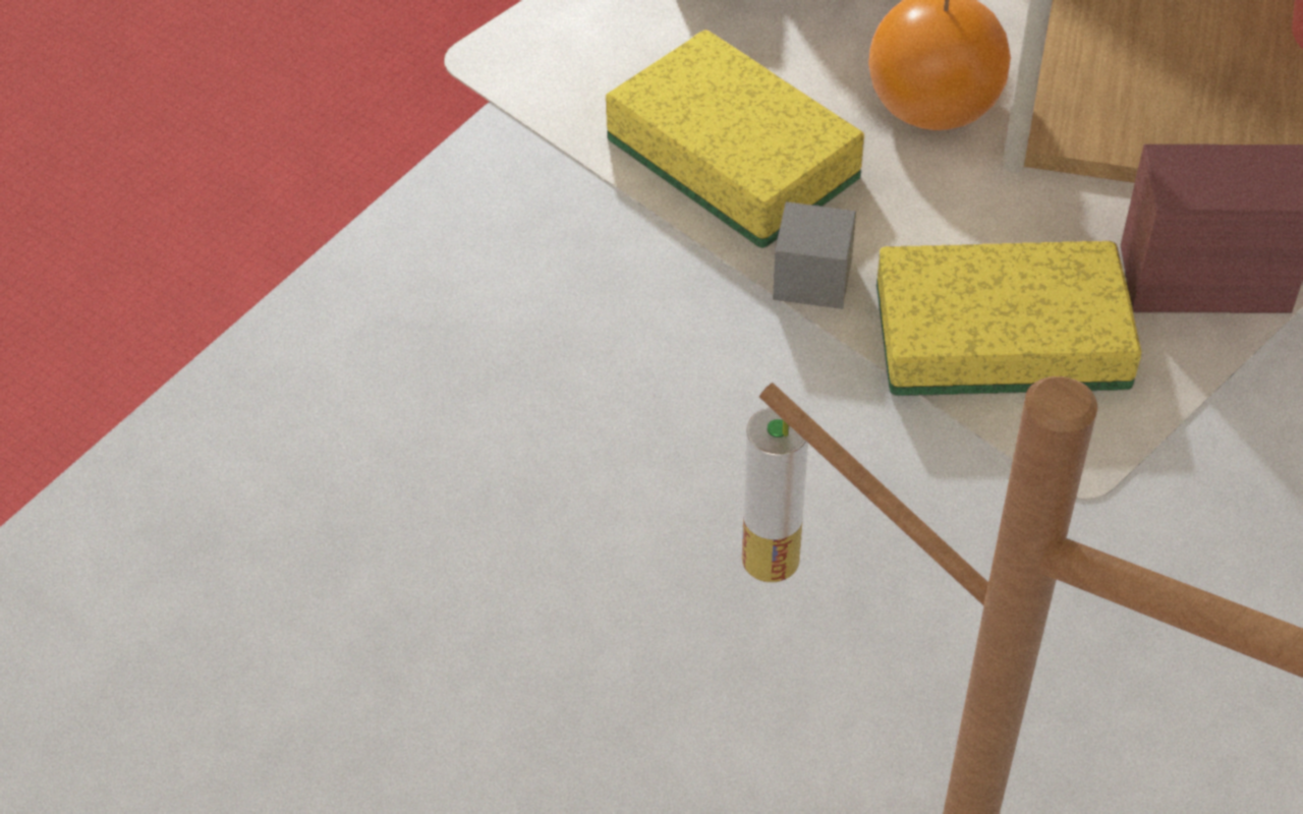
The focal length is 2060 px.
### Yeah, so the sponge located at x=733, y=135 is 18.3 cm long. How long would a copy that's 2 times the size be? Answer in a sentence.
Going by the figure you gave, it's 36.6 cm.

